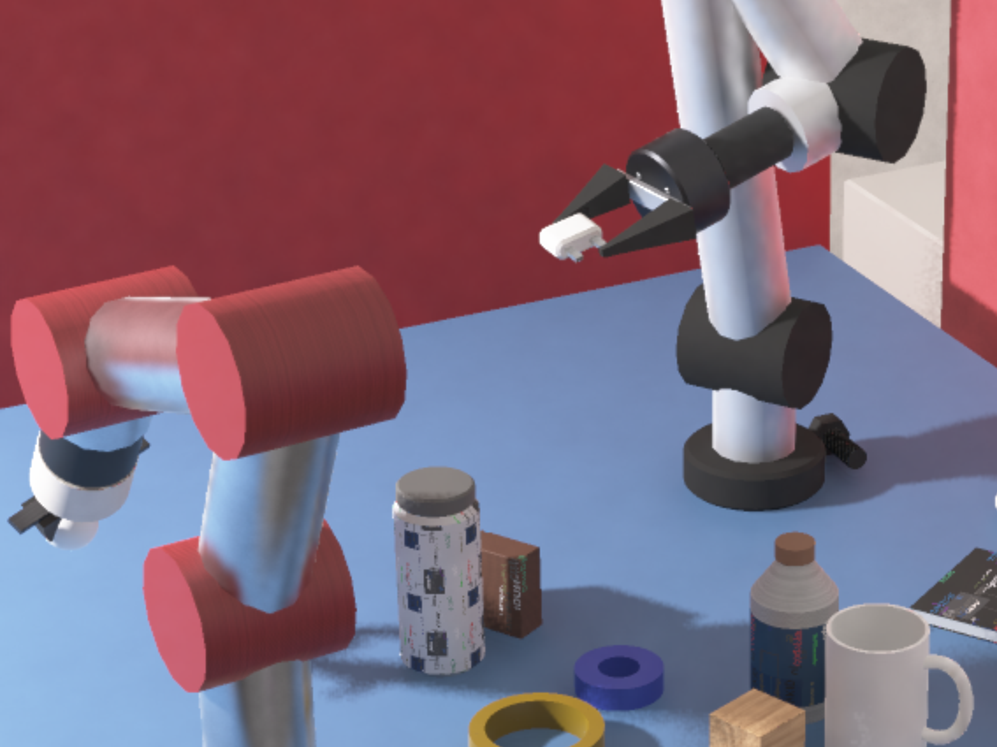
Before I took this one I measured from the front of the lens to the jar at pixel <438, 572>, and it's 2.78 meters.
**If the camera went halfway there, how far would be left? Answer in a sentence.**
It works out to 1.39 meters.

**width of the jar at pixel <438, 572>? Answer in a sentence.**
The span of the jar at pixel <438, 572> from edge to edge is 0.07 meters.

